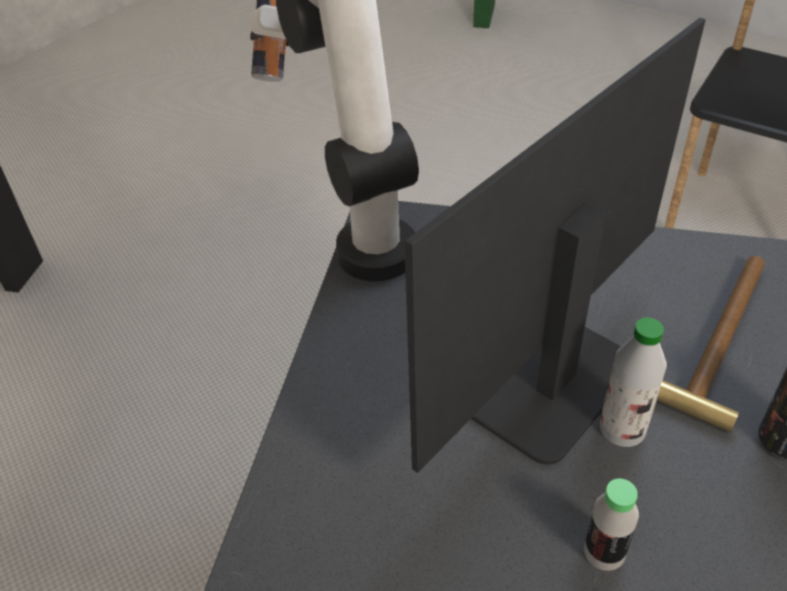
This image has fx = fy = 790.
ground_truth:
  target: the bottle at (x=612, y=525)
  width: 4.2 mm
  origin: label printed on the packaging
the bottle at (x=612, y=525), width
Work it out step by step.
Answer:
4.2 mm can't be right, so I'll go by the picture.
Depth ≈ 79.4 cm
Opposite edges: (592, 517), (634, 531)
Apparent span = √((634 − 592)² + (531 − 517)²) = 44 px
Real span = depth × apparent span / focal length = 79.4 × 44 / 790 = 4.4 cm
